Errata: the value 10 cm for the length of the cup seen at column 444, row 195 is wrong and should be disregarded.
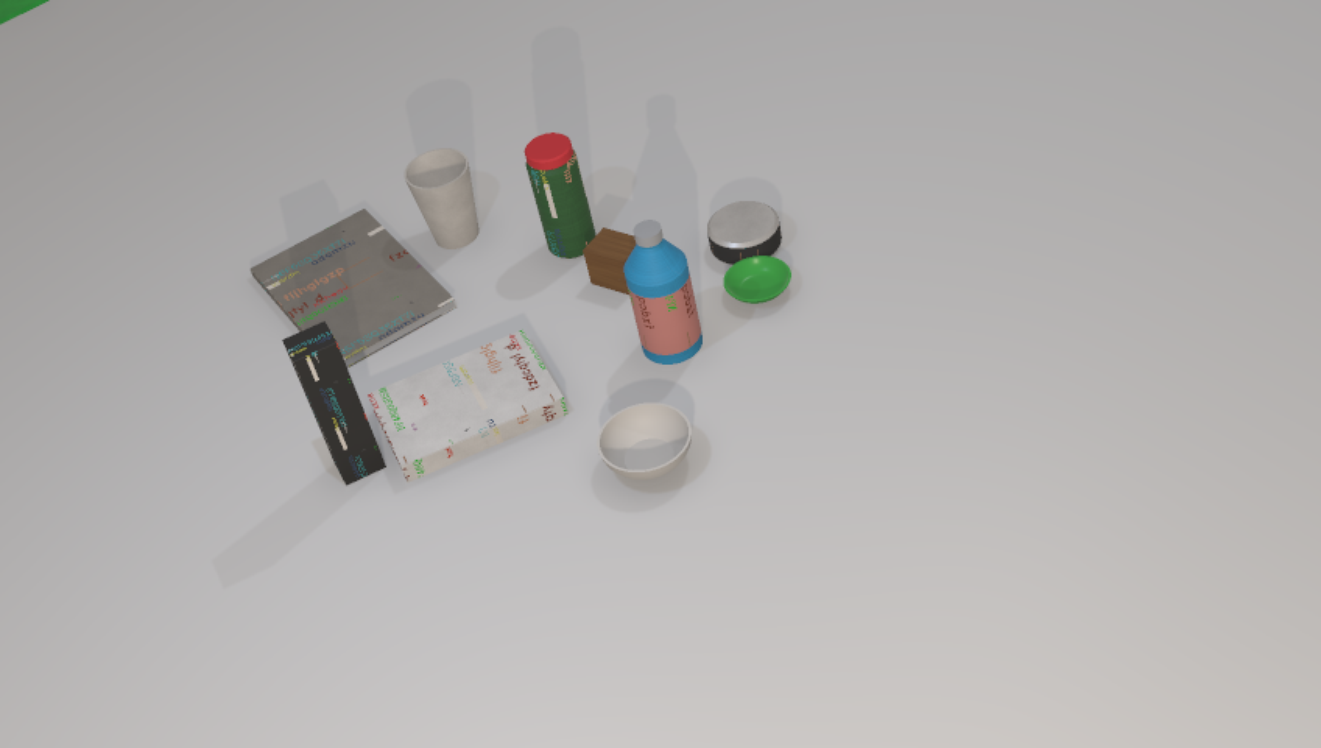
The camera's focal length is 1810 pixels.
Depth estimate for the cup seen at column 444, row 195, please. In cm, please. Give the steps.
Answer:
True size: about 12.1 cm
Endpoints: (428, 152), (471, 242)
Size in pixels = sqrt((471 - 428)^2 + (242 - 152)^2) = 100 px
Distance = focal length * true size / size in pixels = 1810 * 12.1 / 100 = 219.0 cm
